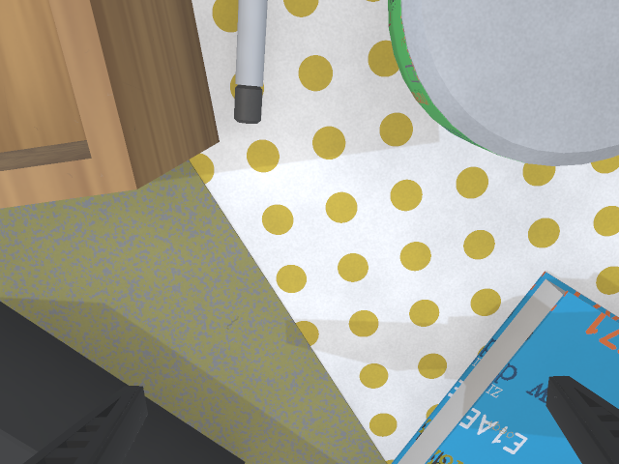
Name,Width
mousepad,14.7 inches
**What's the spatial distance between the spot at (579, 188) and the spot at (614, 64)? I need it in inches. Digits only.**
2.1

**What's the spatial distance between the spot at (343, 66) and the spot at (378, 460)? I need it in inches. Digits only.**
5.7

